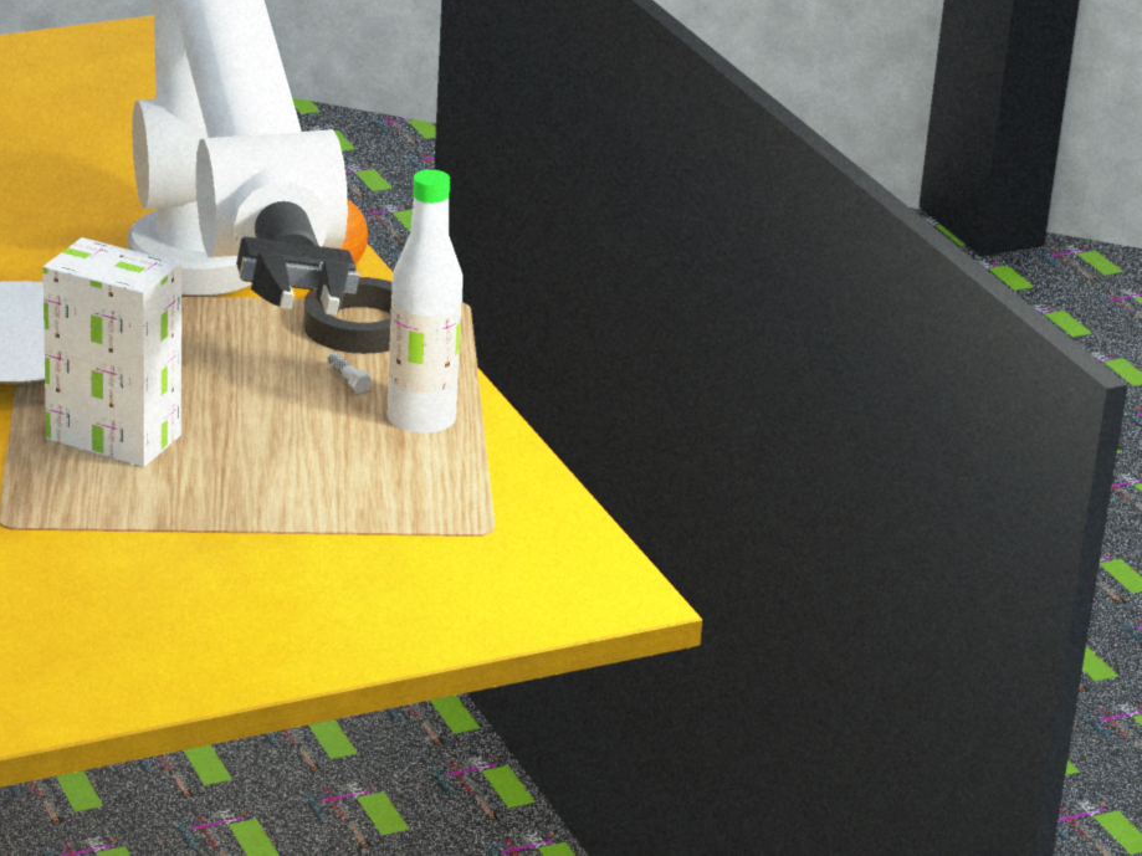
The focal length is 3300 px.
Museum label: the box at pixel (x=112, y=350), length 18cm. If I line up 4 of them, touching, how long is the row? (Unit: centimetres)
72

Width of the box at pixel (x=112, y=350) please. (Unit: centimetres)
11

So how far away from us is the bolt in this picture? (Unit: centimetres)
290

